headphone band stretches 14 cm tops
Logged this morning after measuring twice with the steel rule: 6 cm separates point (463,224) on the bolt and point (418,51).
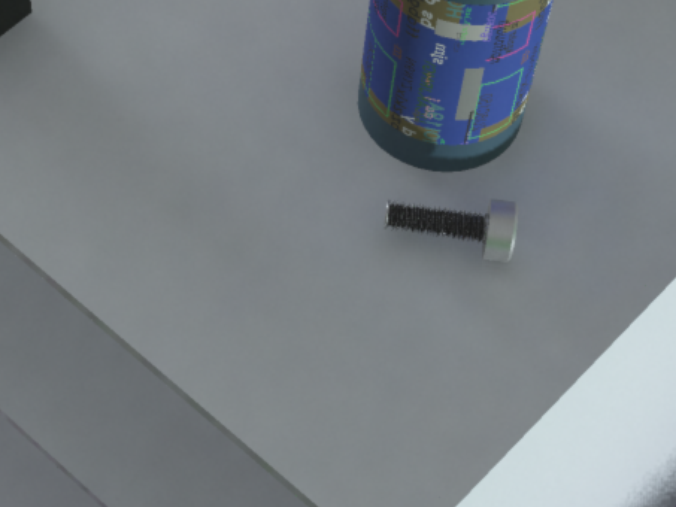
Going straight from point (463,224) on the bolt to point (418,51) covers 6 cm.
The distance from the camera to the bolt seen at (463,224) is 60 cm.
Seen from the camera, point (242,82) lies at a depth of 64 cm.
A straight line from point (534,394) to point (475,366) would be 2 cm long.
